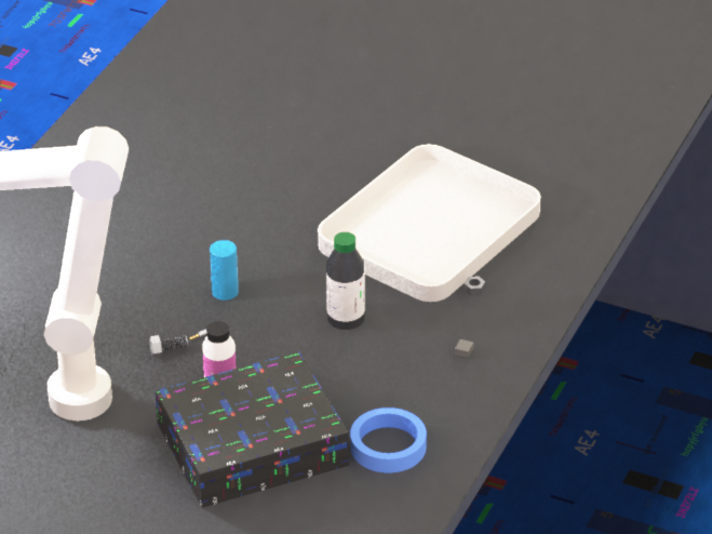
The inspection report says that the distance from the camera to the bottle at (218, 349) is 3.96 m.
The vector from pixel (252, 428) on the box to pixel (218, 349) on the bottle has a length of 0.17 m.
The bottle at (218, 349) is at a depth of 3.96 m.
